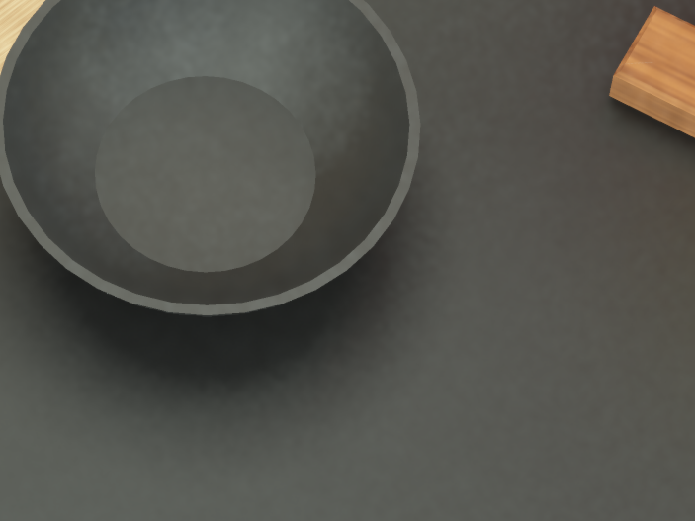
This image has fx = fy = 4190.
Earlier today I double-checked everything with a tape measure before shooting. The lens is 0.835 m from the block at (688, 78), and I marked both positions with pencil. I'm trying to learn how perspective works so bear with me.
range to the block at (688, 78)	0.835 m.
